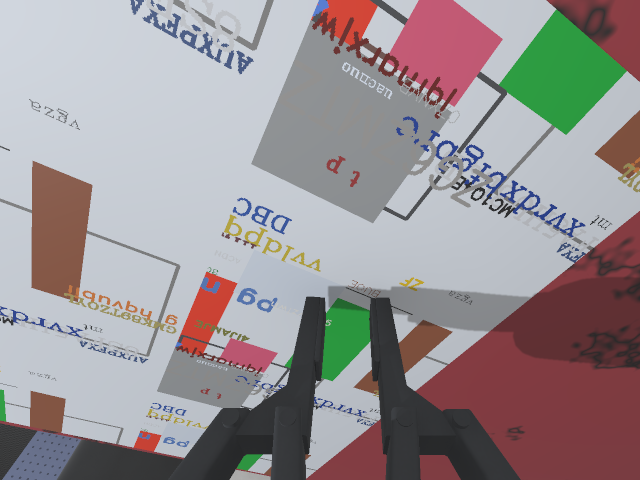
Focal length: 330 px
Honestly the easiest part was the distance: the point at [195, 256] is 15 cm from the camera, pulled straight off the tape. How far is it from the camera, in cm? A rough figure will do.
15 cm

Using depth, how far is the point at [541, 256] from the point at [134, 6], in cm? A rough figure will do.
17 cm

